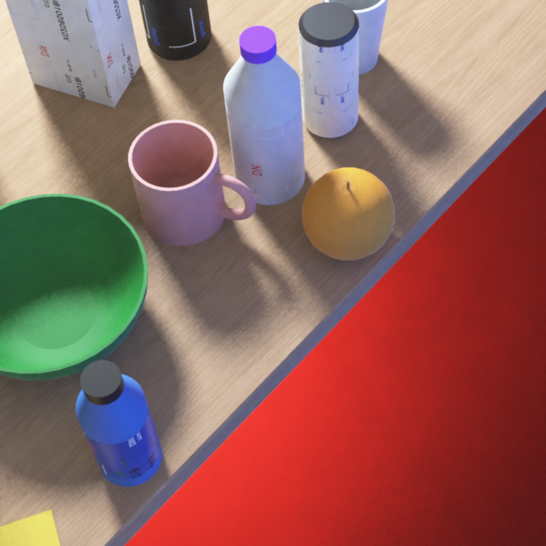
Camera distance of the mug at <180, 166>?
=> 111.5 cm.
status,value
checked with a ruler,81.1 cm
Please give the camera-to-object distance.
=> 81.1 cm.
